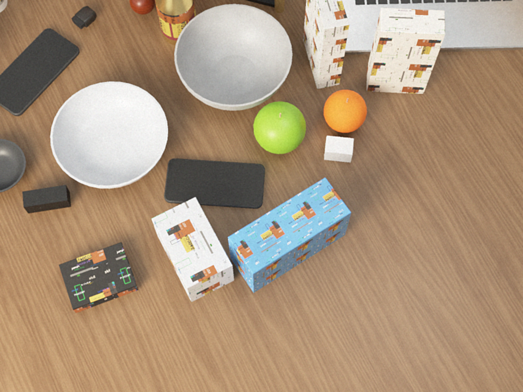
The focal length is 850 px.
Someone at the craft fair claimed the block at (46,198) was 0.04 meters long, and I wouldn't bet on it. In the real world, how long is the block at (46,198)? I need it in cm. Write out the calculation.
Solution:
Distance: about 127.8 cm
Edges: (23, 202), (69, 195)
Apparent span = sqrt((69 - 23)^2 + (202 - 195)^2) = 47 px
Actual span = distance * apparent span / focal length = 127.8 * 47 / 850 = 7.1 cm
